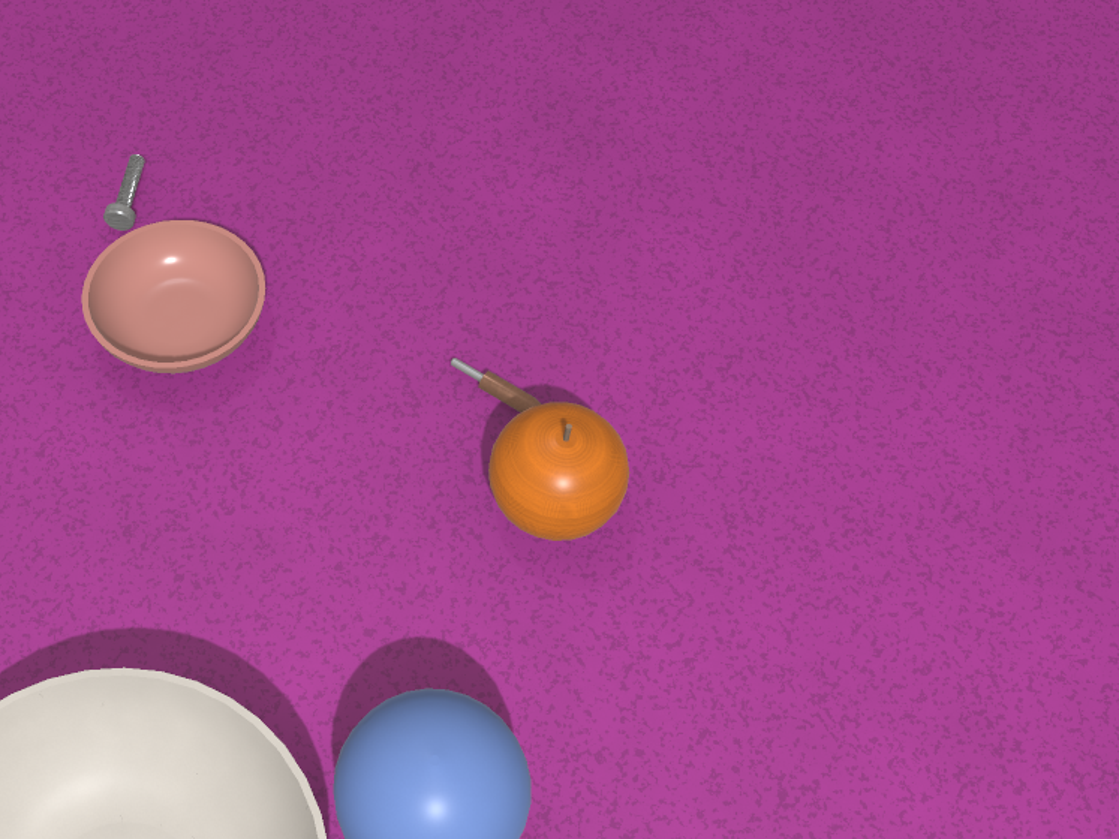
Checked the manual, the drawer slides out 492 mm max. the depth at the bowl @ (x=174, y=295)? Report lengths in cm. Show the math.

Real size ≈ 8.6 cm
Endpoints: (83, 296), (264, 296)
Size in the image = 264 - 83 = 181 px
Focal length ≈ 1290 px
Depth = focal length × real size / size in the image = 1290 × 8.6 / 181 = 61.3 cm
